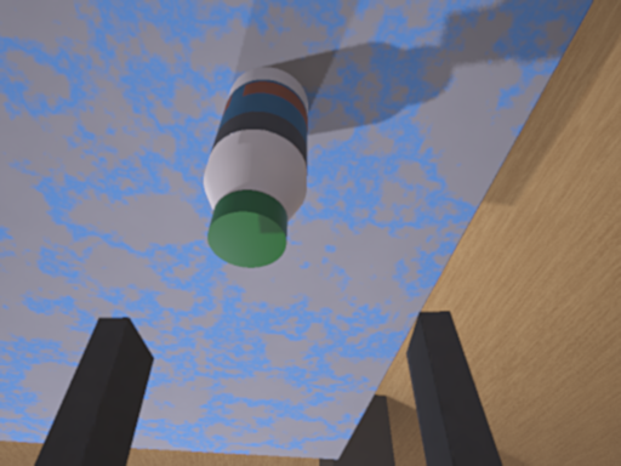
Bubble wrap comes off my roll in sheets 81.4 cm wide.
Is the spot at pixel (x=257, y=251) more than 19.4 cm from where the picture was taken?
nope
